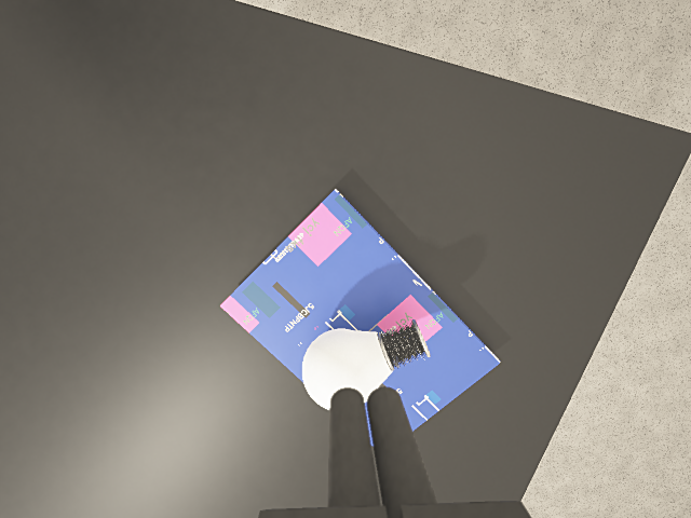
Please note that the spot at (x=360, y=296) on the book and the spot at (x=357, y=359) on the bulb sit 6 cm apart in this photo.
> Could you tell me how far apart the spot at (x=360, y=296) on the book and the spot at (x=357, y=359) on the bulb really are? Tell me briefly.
6 cm
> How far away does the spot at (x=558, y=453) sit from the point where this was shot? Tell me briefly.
The camera is 152.9 cm from the spot at (x=558, y=453).
